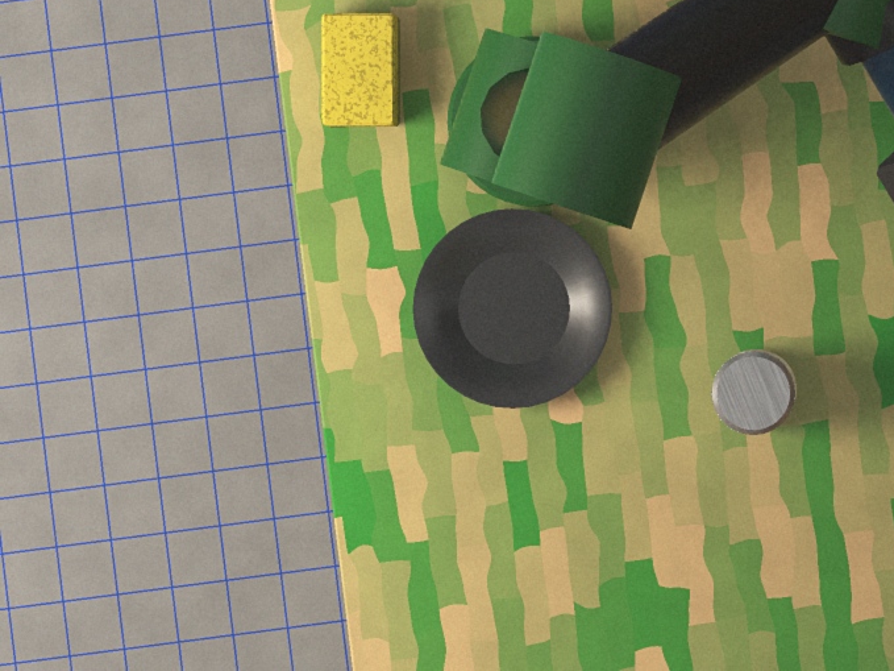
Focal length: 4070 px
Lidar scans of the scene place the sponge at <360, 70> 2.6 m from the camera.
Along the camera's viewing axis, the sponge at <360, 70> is 2.6 m out.
